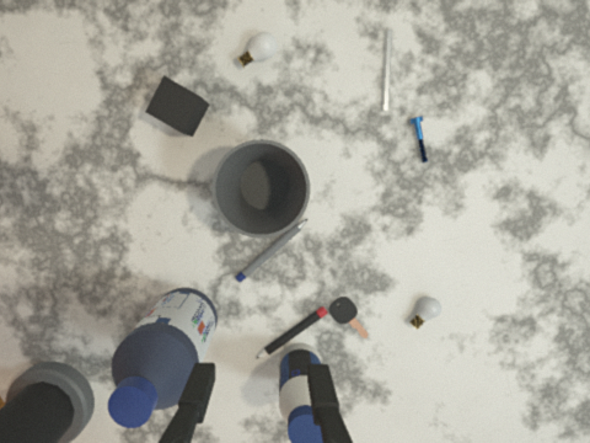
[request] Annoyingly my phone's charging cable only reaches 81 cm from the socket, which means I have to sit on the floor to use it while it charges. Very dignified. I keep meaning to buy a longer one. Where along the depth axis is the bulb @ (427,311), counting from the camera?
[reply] 41 cm
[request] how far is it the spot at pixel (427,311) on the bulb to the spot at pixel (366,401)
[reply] 12 cm
